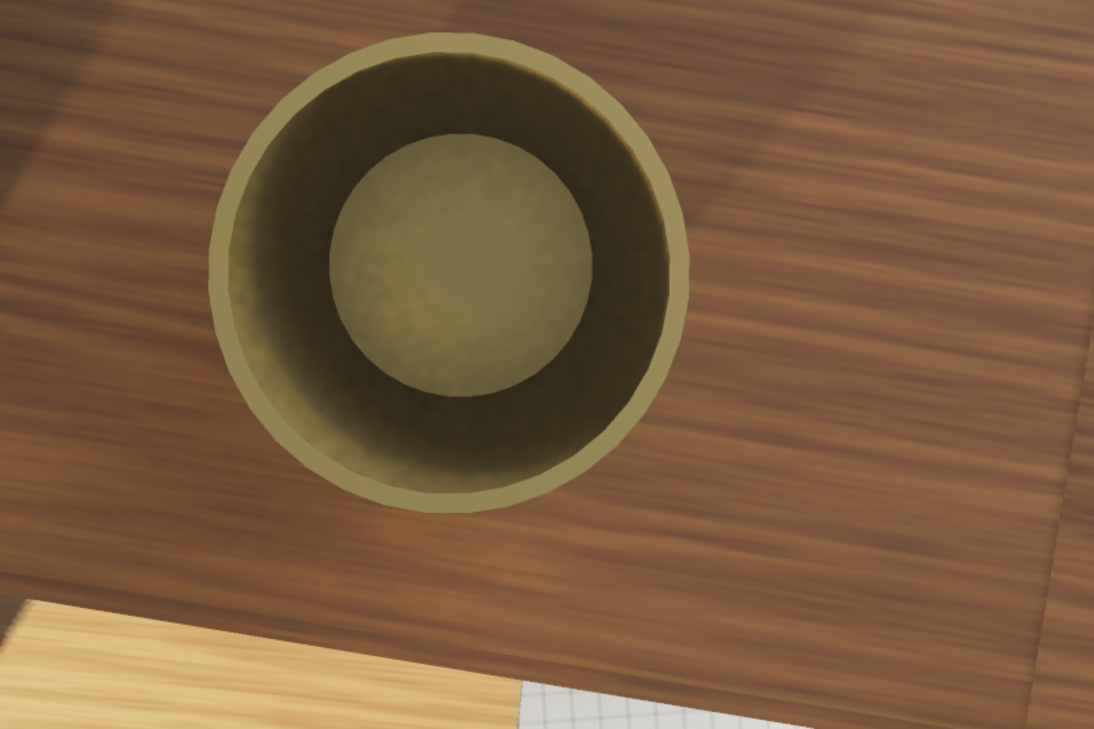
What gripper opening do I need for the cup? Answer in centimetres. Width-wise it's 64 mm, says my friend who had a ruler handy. 6.4 cm
